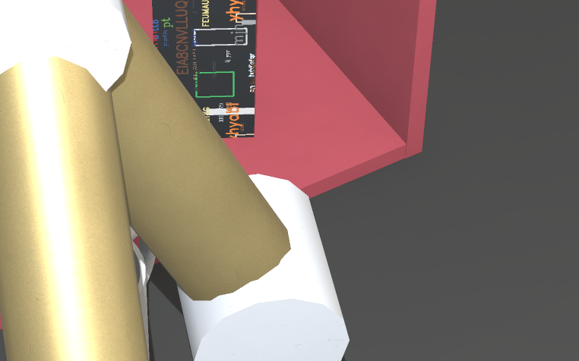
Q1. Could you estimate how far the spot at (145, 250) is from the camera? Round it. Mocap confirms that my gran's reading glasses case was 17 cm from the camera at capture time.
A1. Approx. 124 cm.

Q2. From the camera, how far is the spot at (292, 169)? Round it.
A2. Approx. 133 cm.

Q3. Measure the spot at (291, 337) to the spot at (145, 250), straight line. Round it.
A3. Approx. 25 cm.

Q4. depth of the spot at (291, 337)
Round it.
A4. Approx. 100 cm.

